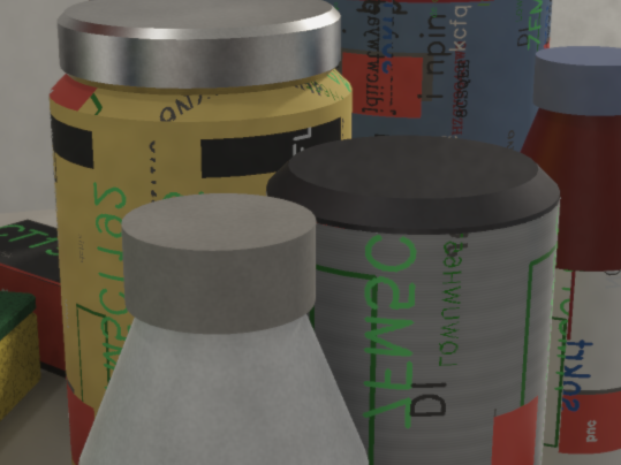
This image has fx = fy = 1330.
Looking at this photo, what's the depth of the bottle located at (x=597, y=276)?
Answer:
0.357m
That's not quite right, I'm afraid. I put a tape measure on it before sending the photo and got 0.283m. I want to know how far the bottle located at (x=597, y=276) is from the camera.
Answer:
0.283m
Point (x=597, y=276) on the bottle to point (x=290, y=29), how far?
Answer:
0.088m
